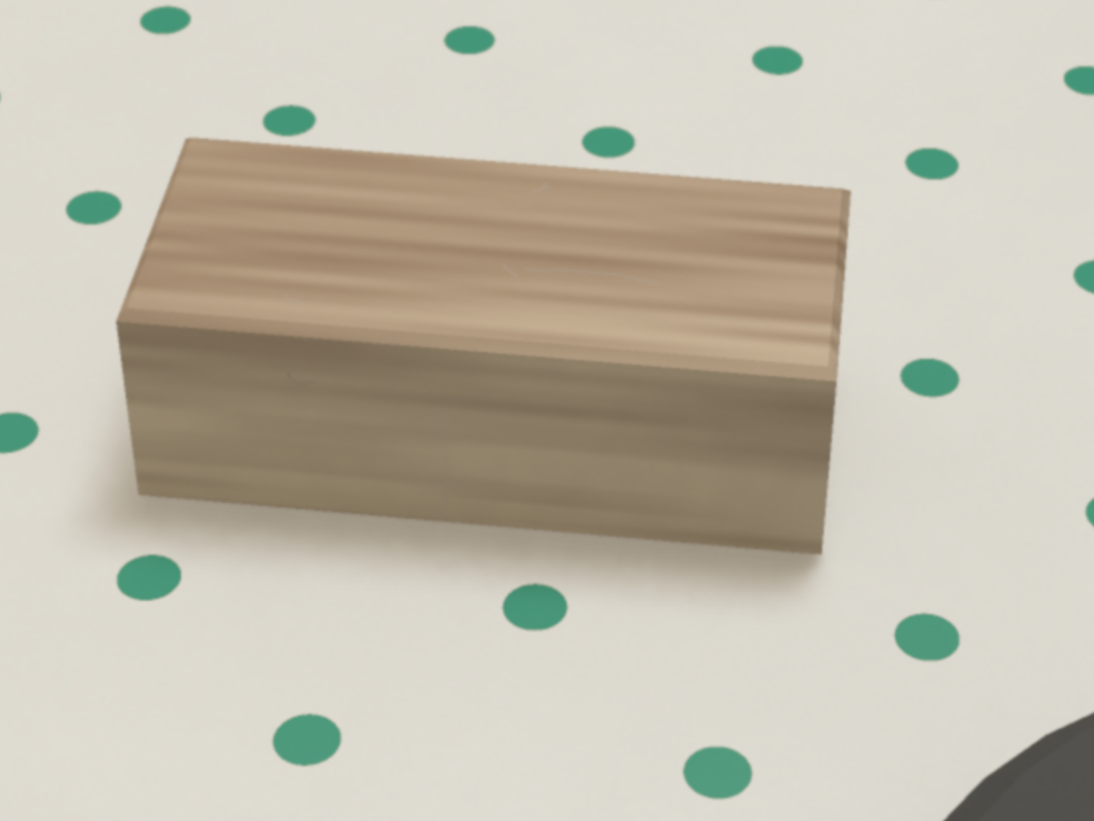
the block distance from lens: 13.6 in.
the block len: 3.5 in.
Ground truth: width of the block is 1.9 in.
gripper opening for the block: 1.9 in.
